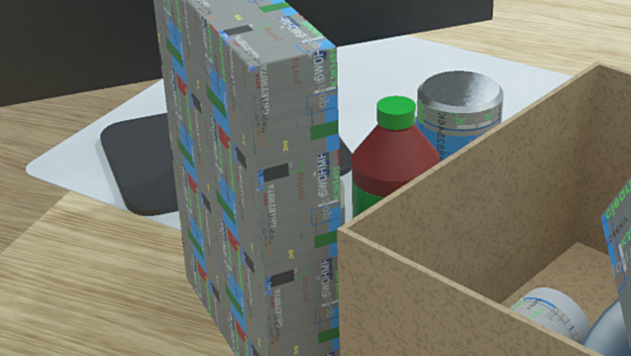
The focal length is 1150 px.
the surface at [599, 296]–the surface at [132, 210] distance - 41.5 cm.
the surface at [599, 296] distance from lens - 91 cm.
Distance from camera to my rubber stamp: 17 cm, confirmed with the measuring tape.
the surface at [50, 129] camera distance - 300.8 cm.
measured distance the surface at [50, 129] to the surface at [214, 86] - 235.4 cm.
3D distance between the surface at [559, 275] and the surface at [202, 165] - 31.6 cm.
